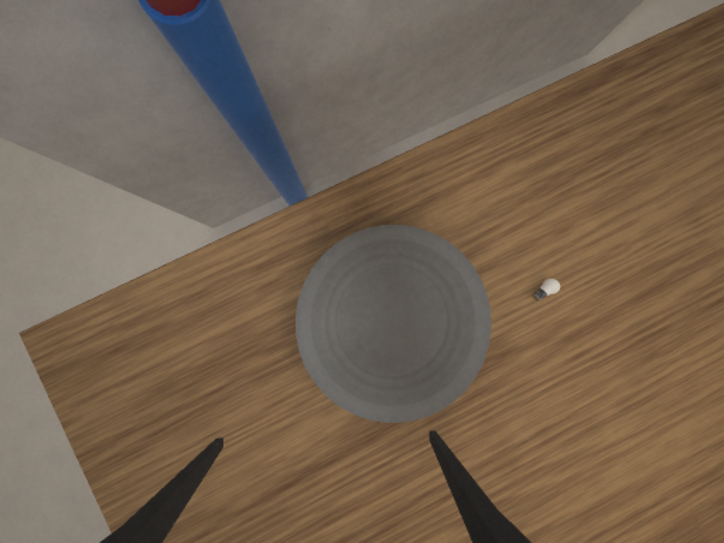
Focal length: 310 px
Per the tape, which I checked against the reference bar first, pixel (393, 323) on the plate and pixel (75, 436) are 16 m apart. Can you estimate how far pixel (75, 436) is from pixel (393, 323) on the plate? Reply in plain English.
I think there's been a mix-up: it looks like 15.6 in, not 16 m.

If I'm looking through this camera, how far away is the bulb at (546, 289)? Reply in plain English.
15 in.

